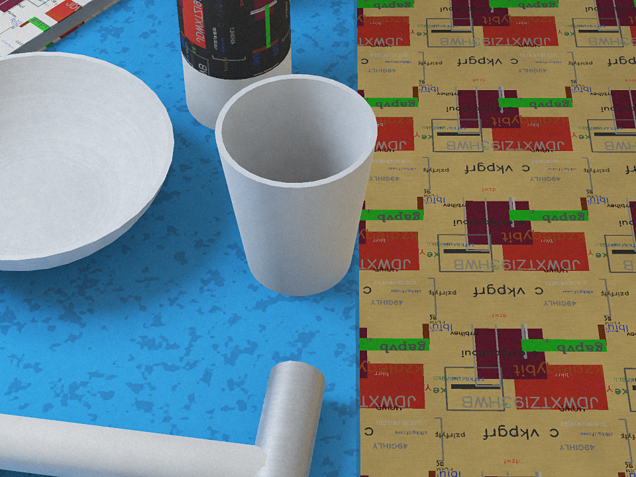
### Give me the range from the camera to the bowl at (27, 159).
about 842 millimeters

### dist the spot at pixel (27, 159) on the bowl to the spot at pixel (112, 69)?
about 68 millimeters

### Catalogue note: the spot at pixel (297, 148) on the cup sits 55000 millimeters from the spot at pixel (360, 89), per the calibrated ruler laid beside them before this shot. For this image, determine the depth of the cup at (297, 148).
about 784 millimeters

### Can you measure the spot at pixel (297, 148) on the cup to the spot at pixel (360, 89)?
55000 millimeters can't be right. It looks like about 1014 millimeters.

